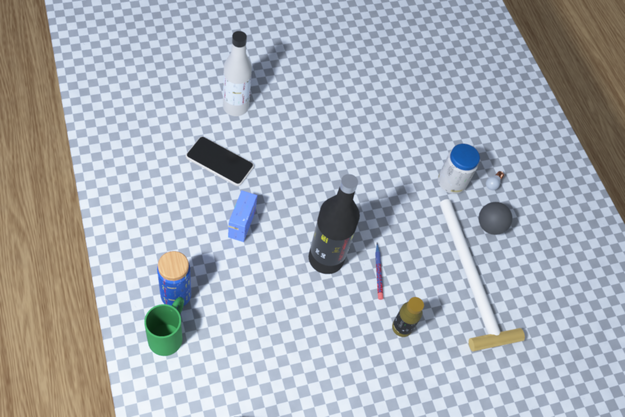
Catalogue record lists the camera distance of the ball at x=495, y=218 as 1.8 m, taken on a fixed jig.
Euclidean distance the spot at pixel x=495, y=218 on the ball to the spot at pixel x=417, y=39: 0.6 m
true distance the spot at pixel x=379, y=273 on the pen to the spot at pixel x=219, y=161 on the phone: 0.5 m
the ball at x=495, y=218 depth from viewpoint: 1.8 m
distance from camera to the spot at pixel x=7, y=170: 3 m
